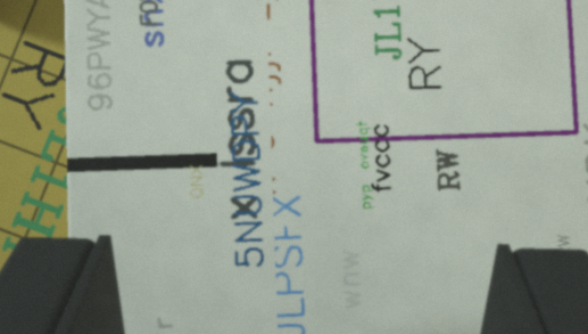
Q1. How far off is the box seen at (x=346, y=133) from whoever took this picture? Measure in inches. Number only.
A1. 6

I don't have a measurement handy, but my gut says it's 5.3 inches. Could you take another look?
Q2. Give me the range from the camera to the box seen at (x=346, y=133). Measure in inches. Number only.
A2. 6

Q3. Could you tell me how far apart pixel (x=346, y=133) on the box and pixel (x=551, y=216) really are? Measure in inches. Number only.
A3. 1.9

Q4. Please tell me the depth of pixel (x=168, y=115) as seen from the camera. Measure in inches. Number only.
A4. 6

